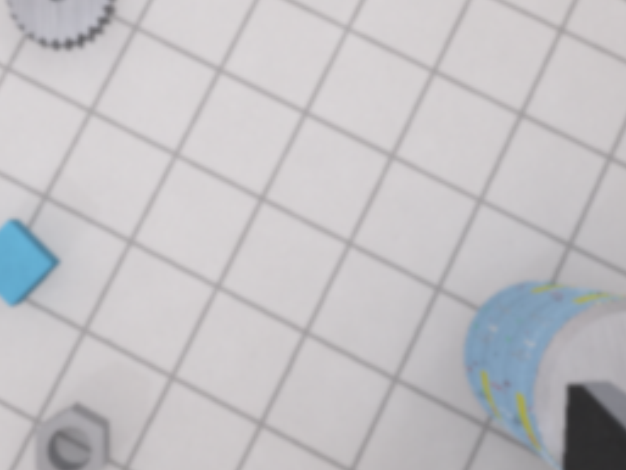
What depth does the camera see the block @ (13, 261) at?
I'd say 39.8 centimeters.
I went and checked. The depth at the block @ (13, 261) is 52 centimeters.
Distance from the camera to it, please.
That's 52 centimeters.
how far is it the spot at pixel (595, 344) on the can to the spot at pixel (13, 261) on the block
33.6 centimeters
